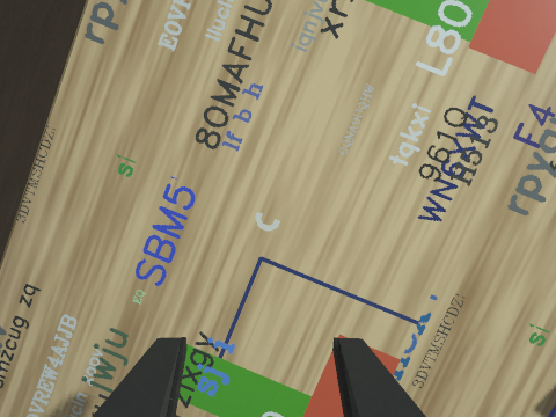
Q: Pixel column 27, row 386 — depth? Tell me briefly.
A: About 25.2 centimetres from the camera.
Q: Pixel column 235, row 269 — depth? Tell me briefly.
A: Around 23.8 centimetres.
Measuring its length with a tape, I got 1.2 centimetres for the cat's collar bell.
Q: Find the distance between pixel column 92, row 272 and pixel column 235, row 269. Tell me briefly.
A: roughly 6.9 centimetres
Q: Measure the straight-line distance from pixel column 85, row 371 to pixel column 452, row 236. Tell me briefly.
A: They're about 18.5 centimetres apart.
